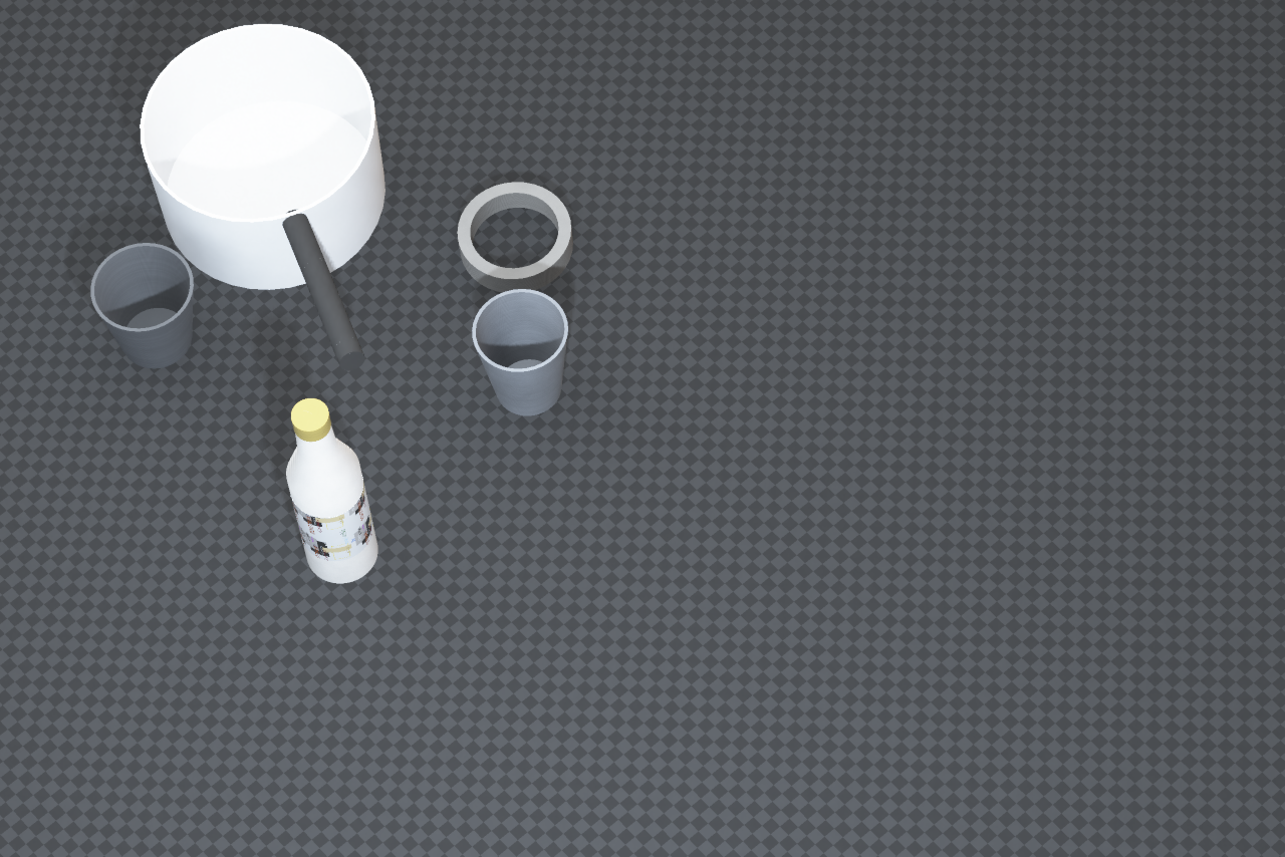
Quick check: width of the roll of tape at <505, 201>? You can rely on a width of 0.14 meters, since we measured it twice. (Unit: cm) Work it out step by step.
True size ≈ 14.0 cm (your figure)
No estimate is needed, so the answer is 14.0 cm.
